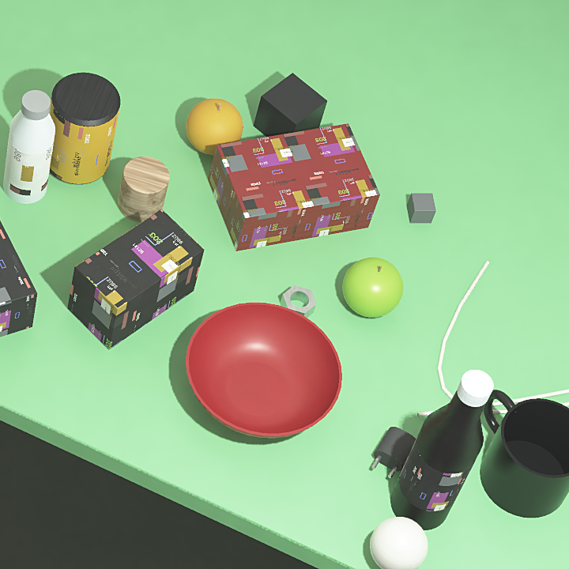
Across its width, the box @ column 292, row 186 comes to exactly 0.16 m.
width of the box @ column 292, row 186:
0.16 m
